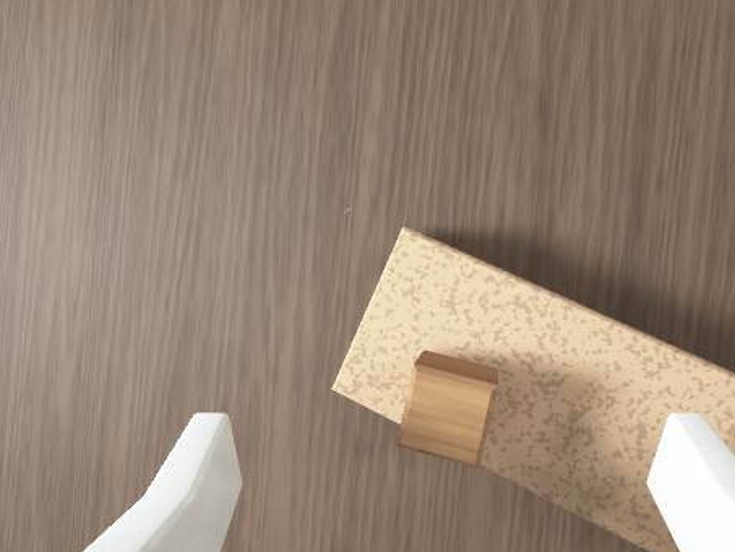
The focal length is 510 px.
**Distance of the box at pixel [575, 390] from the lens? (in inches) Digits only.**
5

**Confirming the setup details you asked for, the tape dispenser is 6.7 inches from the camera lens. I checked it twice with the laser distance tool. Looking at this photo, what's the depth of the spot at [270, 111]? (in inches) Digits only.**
6.7

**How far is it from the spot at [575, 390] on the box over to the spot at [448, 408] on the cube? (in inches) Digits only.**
1.4

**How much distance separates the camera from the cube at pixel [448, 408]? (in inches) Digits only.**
4.6

